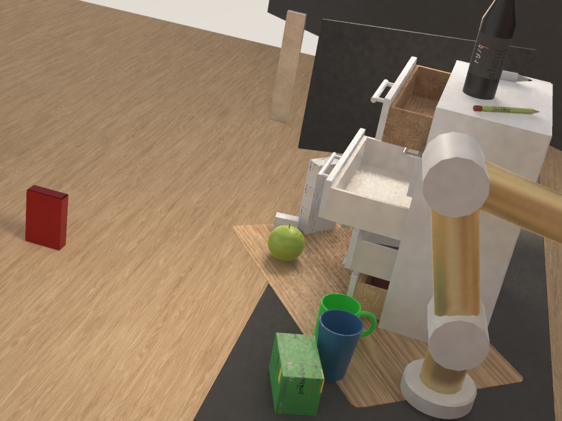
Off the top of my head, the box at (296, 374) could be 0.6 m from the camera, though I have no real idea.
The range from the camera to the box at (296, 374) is 1.3 m.
